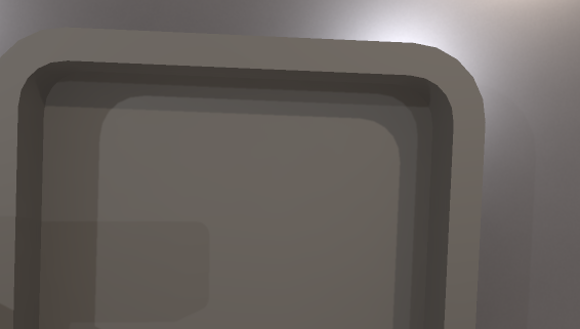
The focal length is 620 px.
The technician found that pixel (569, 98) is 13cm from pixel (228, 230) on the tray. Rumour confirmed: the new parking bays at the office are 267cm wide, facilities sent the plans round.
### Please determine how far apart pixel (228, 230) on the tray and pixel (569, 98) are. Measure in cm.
In the real scene, pixel (228, 230) on the tray and pixel (569, 98) are separated by 13cm, point to point.

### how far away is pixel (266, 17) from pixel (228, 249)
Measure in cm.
The vector from pixel (228, 249) to pixel (266, 17) has a length of 8cm.

